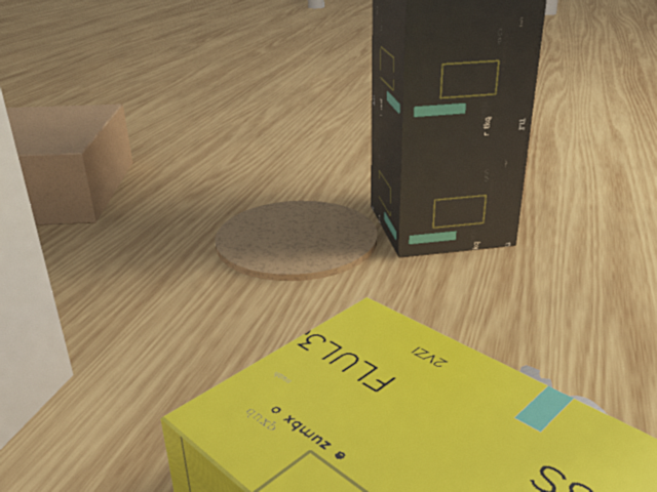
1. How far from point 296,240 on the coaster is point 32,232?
The Euclidean distance from point 296,240 on the coaster to point 32,232 measures 157 millimeters.
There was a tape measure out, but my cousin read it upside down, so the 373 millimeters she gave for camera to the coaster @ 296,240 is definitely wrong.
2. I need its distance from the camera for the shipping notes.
The coaster @ 296,240 is at a depth of 374 millimeters.
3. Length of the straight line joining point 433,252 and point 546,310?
Between point 433,252 and point 546,310, the distance is 72 millimeters.
